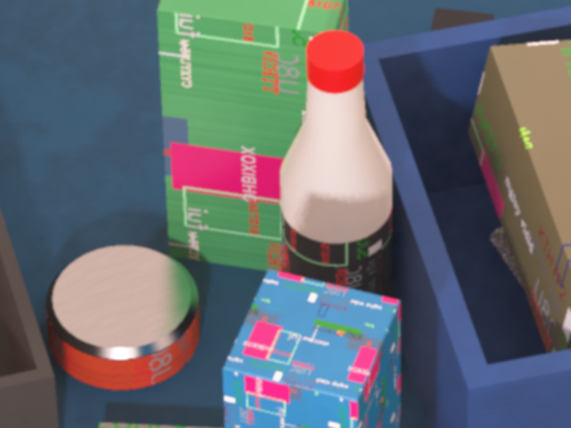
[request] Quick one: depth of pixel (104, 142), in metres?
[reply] Pixel (104, 142) sits about 2.67 m away.
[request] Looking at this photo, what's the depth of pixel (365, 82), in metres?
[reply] Approximately 2.54 m.
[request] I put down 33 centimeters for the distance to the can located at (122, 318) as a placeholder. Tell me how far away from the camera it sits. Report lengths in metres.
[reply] Roughly 2.53 m.
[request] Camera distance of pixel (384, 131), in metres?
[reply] Maybe 2.51 m.
